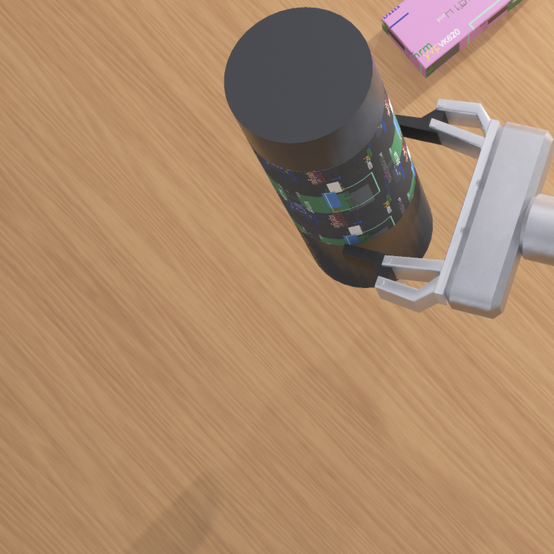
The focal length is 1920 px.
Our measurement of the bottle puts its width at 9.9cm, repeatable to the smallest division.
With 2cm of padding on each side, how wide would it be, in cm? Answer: That comes to 13.9cm.
